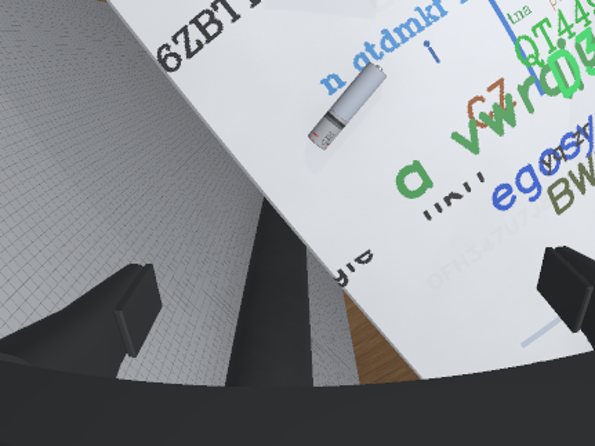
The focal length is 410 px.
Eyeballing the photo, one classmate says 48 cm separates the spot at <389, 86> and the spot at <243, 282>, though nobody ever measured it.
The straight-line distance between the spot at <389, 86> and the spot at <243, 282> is 44.6 cm.
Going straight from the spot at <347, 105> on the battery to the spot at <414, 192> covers 5.8 cm.
